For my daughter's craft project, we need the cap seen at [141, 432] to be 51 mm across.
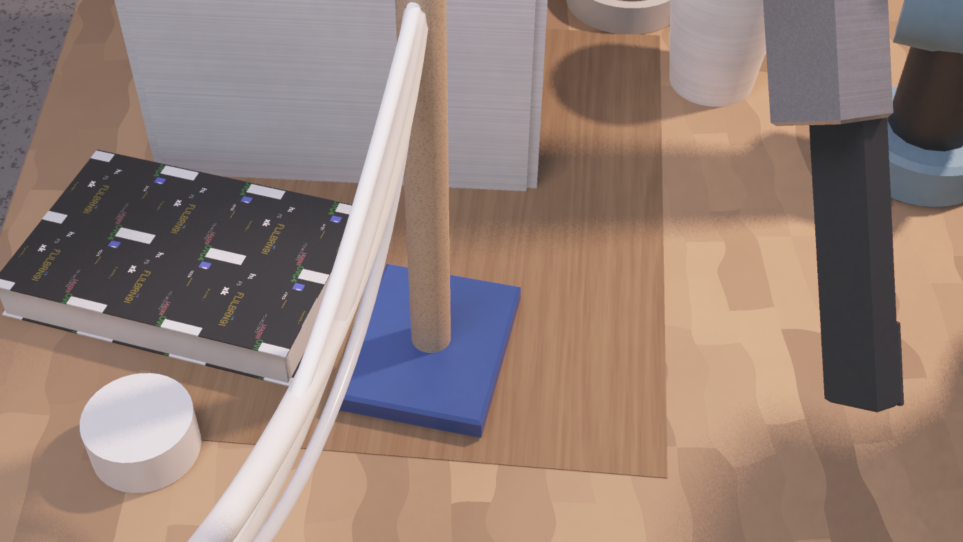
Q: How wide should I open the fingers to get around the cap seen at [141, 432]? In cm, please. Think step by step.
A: Depth ≈ 63.8 cm
Edges: (86, 449), (195, 416)
Size in the image = √((195 - 86)² + (449 - 416)²) = 114 px
Focal length ≈ 1220 px
Actual size = depth × size in the image / focal length = 63.8 × 114 / 1220 = 6.0 cm
